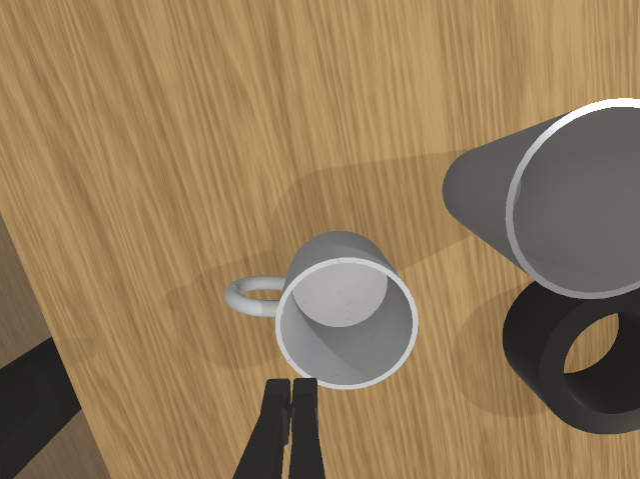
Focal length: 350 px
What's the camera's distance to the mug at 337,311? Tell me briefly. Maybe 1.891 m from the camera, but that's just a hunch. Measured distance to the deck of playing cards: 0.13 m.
It's about 0.271 m away.

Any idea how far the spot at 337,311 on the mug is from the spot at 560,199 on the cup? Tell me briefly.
They're about 0.168 m apart.

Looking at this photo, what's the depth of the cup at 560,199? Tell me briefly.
Its depth is about 0.216 m.

